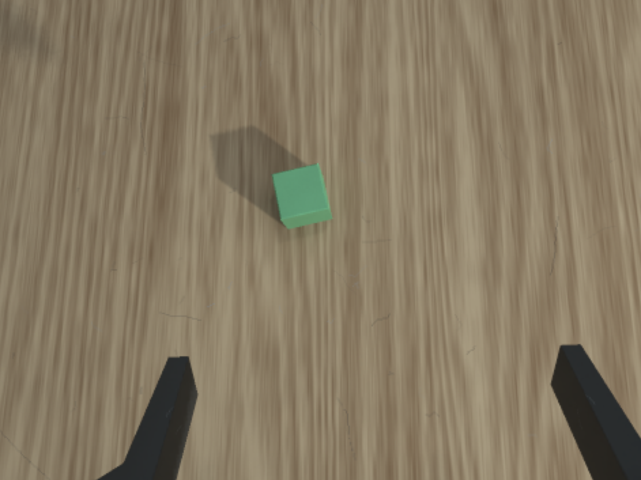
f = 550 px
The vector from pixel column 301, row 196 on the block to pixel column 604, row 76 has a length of 16.5 cm.
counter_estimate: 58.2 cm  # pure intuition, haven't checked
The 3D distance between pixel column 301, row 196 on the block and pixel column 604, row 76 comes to 16.5 cm.
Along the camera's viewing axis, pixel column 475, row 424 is 24.7 cm out.
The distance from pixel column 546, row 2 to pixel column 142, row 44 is 21.8 cm.
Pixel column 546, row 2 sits 28 cm from the camera.
